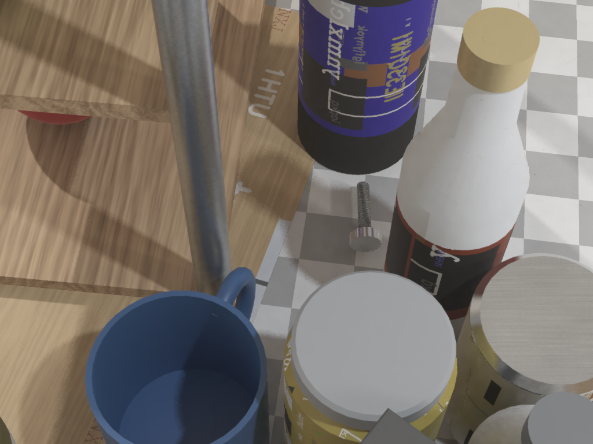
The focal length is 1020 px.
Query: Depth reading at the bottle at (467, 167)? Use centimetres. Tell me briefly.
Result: About 44.2 centimetres.
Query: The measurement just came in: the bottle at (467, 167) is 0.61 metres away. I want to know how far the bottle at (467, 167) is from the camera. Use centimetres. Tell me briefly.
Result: I'll go with the given 61 centimetres.
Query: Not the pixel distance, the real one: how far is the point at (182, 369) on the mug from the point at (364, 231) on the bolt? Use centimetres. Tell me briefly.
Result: 18.3 centimetres
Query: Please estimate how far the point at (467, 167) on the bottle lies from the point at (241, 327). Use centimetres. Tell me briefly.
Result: I get 18.7 centimetres.
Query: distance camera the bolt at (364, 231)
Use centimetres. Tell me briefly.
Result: 82.5 centimetres from the camera.
